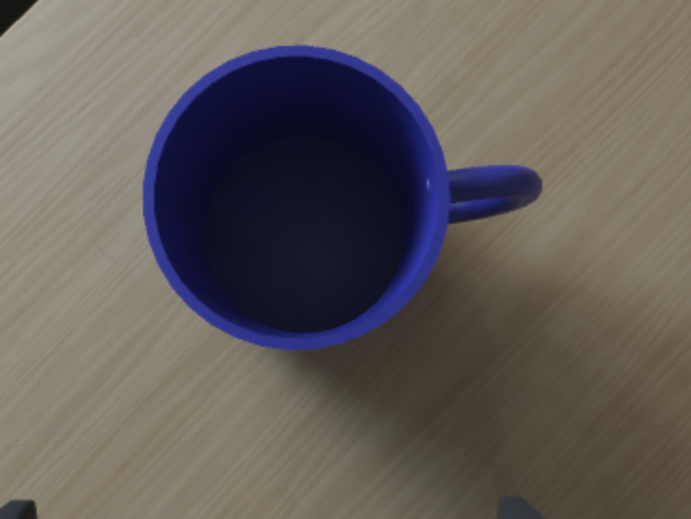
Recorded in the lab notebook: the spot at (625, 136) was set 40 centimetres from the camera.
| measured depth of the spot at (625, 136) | 40 centimetres. |
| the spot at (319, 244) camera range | 38.9 centimetres. |
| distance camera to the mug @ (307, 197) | 39 centimetres. |
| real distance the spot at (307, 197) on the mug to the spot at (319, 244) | 2.1 centimetres. |
